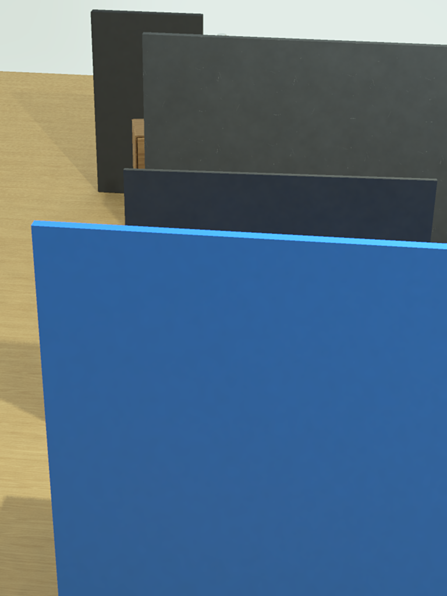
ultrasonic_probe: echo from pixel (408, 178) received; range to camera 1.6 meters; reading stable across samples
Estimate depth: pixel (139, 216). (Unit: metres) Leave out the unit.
1.7
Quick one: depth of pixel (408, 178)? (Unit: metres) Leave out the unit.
1.6
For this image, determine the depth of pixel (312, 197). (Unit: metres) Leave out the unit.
1.6
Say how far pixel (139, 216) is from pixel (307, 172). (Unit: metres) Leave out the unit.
0.6
